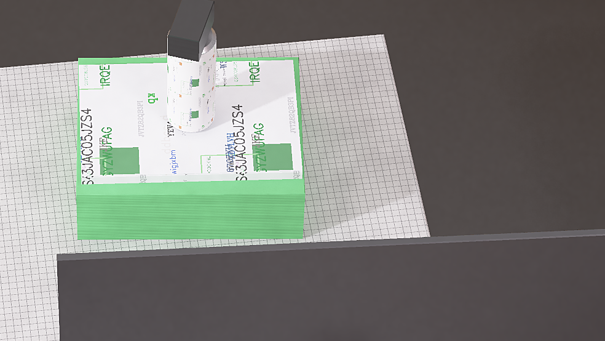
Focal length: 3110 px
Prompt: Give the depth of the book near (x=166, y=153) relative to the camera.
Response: about 3.4 meters

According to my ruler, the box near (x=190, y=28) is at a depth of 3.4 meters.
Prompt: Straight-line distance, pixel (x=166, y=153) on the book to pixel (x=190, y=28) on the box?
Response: about 0.2 meters

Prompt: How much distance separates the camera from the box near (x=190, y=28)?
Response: 3.4 meters

